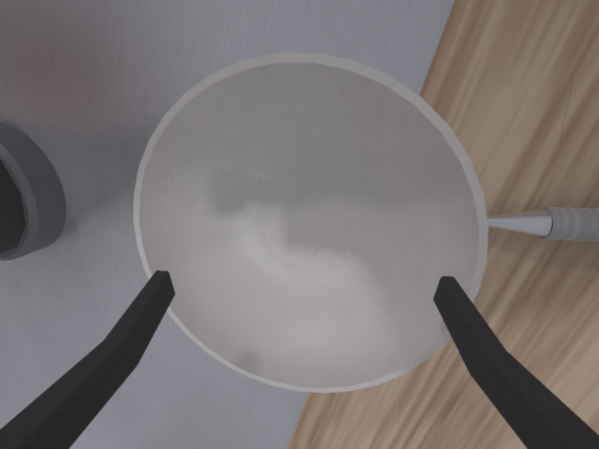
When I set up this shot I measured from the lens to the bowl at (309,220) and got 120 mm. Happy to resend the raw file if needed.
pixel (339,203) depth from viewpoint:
115 mm
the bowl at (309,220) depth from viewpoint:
120 mm
